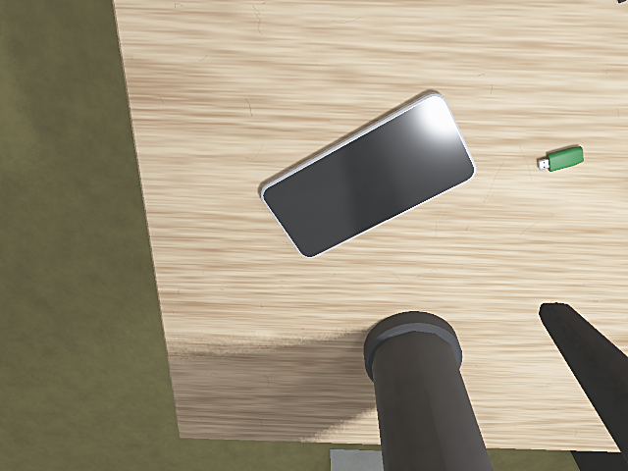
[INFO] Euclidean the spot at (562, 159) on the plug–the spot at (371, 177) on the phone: 14.4 cm
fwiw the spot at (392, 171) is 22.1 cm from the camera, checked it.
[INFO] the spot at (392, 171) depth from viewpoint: 22.1 cm
